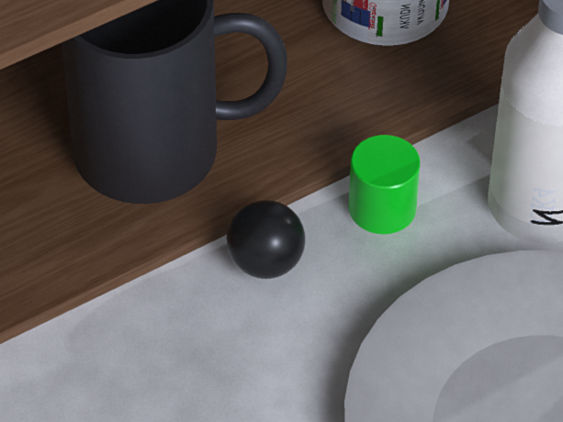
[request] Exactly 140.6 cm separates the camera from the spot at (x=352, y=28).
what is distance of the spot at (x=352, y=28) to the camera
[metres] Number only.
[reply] 1.406
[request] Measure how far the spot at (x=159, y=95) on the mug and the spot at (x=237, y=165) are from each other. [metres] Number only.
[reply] 0.106
